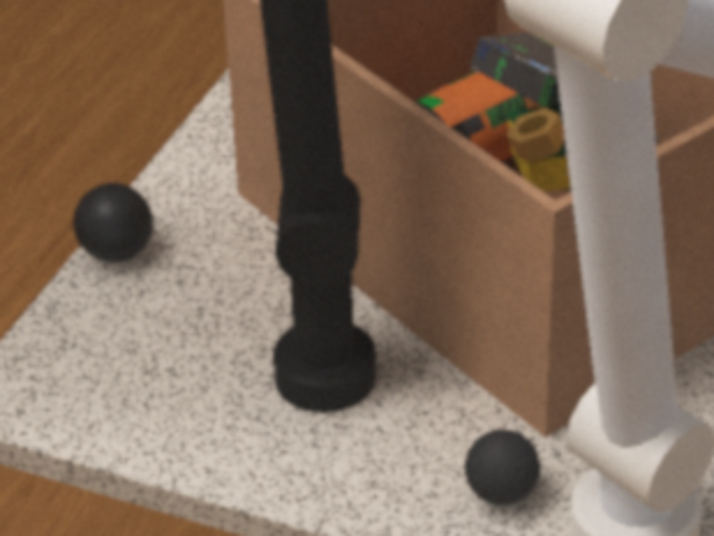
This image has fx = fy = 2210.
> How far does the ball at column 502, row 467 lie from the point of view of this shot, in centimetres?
160 centimeters
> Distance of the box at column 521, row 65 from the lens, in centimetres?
178 centimeters
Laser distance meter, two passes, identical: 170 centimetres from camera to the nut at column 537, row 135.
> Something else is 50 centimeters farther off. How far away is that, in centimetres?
220 centimeters
